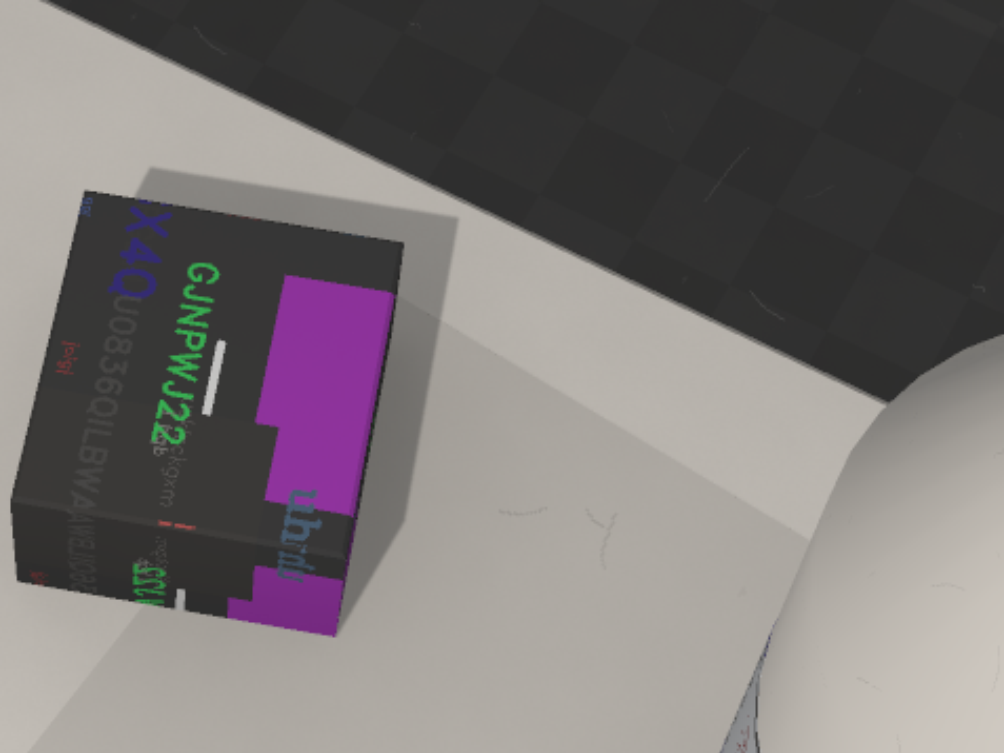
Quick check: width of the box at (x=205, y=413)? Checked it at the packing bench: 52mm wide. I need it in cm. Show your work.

True size = 5.2 cm (from the question)
So the width is 5.2 cm.
